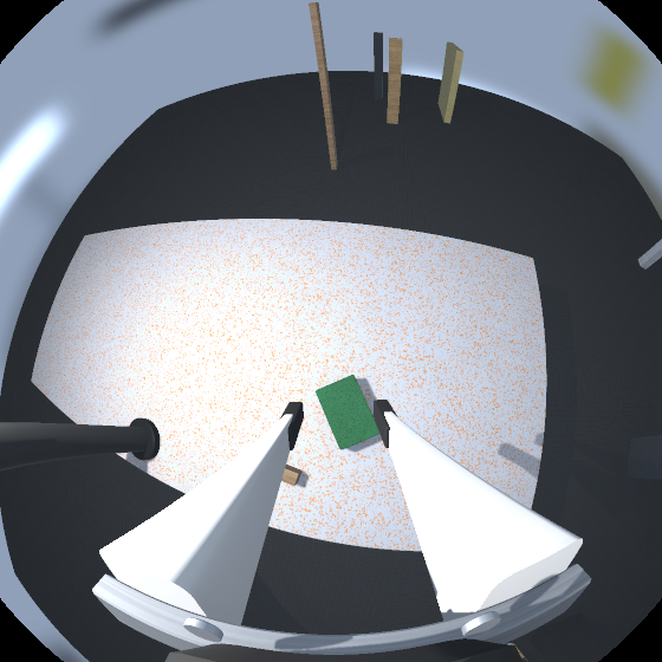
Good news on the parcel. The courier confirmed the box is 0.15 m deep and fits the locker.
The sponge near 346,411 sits 0.387 m from the camera.
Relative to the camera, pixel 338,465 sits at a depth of 0.396 m.
